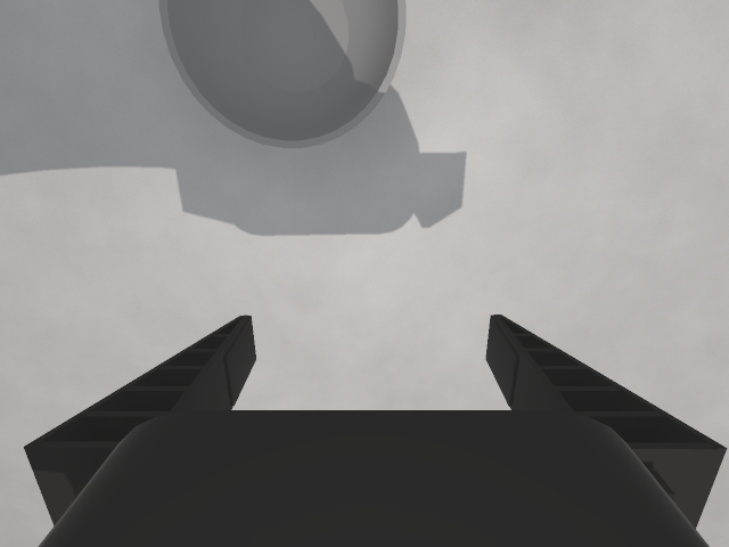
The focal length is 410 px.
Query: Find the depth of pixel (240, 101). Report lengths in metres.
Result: 0.177 m
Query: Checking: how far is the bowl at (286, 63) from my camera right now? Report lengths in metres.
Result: 0.182 m
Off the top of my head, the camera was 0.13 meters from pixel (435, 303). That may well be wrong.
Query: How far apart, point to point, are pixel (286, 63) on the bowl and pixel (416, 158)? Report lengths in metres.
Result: 0.074 m
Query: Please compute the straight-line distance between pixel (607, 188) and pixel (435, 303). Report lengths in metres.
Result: 0.107 m
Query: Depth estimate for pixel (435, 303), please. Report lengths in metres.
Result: 0.234 m
